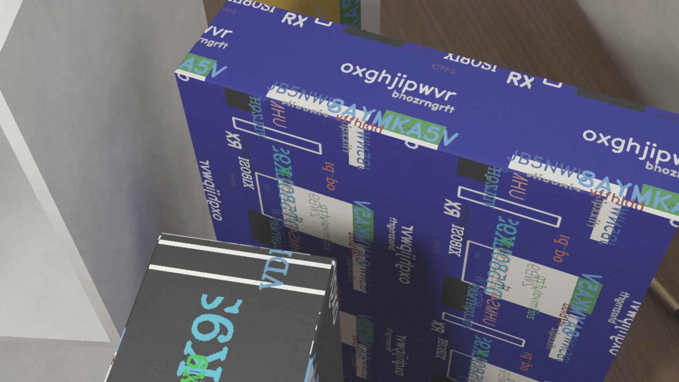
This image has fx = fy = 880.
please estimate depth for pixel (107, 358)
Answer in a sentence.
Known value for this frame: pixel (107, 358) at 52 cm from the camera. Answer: The depth of pixel (107, 358) is 52 cm.
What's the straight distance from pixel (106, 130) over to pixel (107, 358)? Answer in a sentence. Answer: The vector from pixel (106, 130) to pixel (107, 358) has a length of 23.7 cm.
